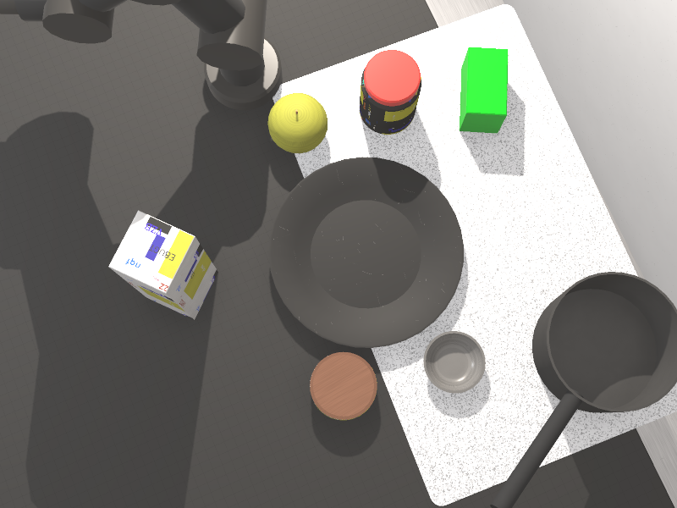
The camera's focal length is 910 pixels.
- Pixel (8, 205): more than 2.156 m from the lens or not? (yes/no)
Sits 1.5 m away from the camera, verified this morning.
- no
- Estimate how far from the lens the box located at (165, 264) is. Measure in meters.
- about 1.22 m
